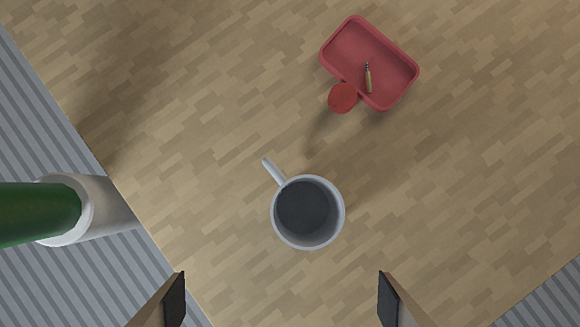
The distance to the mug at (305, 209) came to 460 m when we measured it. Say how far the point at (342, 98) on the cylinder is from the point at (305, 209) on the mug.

Just about 144 mm.

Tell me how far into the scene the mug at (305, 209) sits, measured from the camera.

About 456 mm, going by the photo. Is 460 m a typo?

